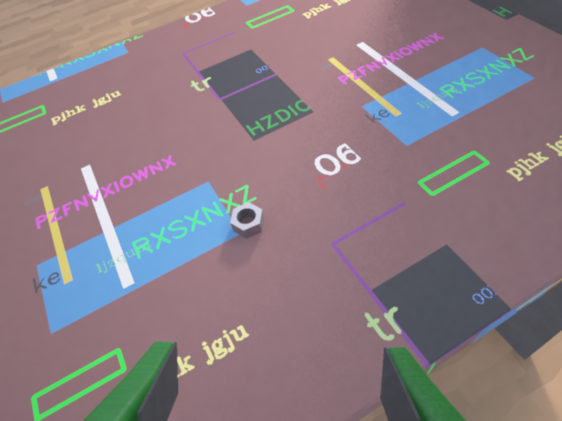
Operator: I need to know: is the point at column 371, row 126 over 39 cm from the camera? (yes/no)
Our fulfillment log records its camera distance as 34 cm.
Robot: no
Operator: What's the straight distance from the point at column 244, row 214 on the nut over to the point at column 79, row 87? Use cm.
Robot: Straight line: 26 cm.
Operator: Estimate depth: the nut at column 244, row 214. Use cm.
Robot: That's 30 cm.
